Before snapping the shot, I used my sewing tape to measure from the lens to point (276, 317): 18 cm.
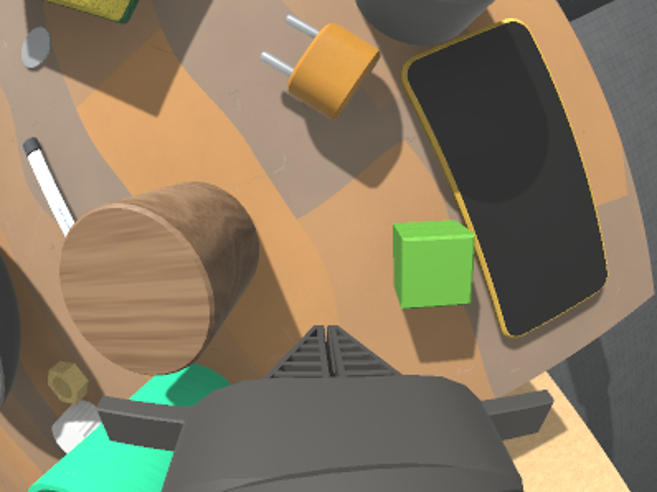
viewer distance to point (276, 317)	18 cm
